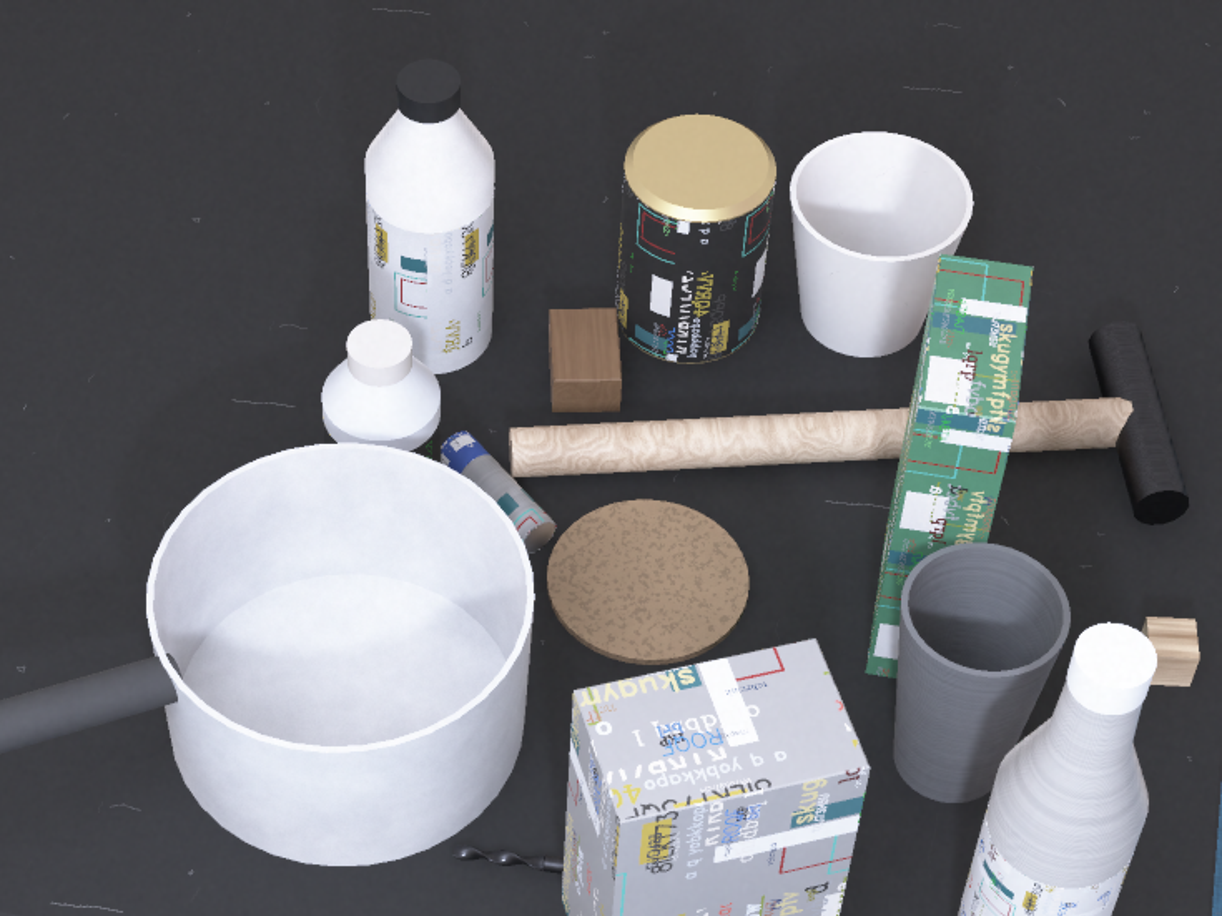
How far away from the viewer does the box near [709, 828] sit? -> The camera is separated from the box near [709, 828] by 1.096 m.
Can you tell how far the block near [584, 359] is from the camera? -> The z-distance from the camera to the block near [584, 359] is 1.402 m.
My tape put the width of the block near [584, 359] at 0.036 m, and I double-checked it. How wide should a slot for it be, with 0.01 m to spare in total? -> Going by the figure you gave, it's 0.046 m.
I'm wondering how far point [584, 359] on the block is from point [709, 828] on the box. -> A straight line from point [709, 828] on the box to point [584, 359] on the block would be 0.393 m long.
